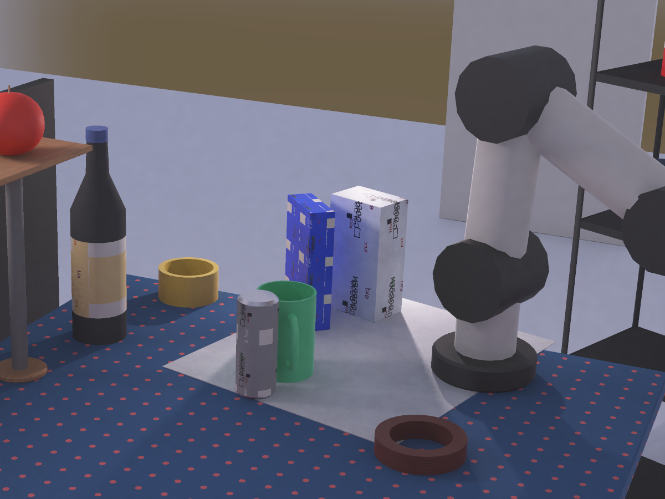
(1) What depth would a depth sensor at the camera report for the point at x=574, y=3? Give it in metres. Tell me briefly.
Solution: 4.68 metres, roughly.
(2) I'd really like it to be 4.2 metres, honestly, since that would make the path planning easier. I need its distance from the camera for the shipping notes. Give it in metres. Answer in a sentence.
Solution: The depth is 4.68 metres.
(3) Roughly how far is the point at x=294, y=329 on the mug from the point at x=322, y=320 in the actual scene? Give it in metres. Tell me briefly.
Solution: 0.23 metres or so.
